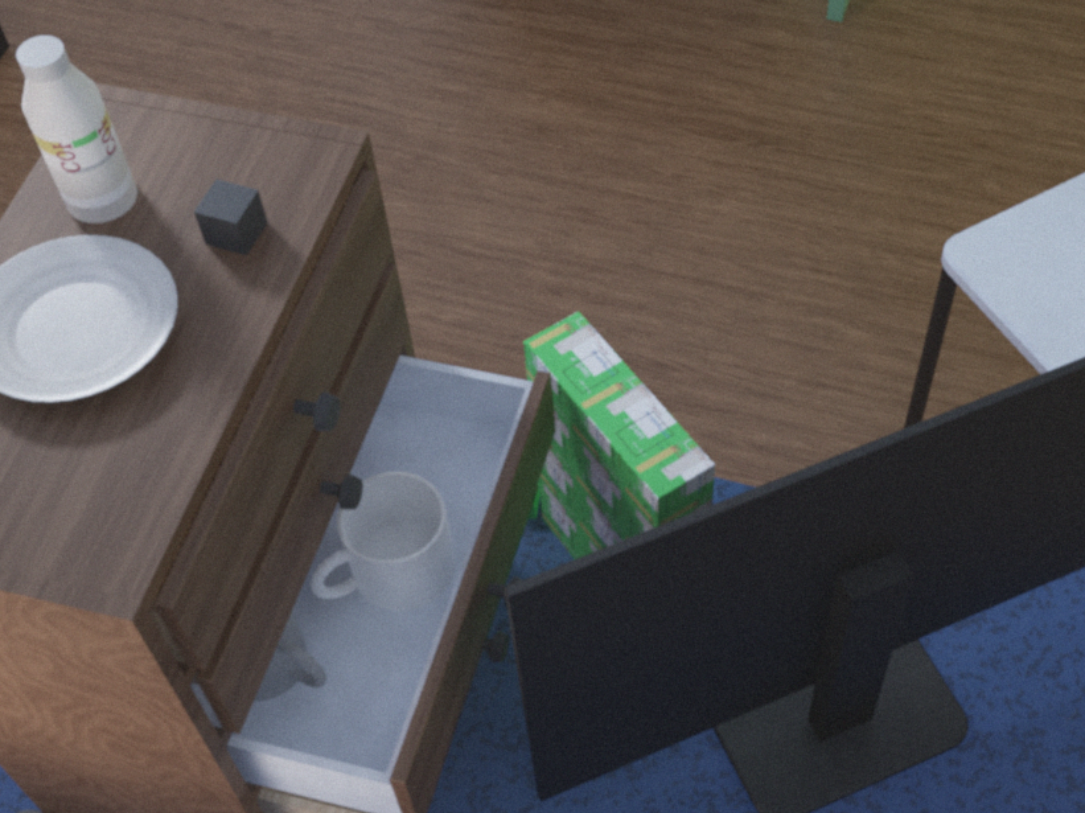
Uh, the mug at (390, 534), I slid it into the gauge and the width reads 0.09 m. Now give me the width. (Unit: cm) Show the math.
Physical size = 9.0 cm (as stated)
There's nothing to calculate: the width is 9.0 cm.
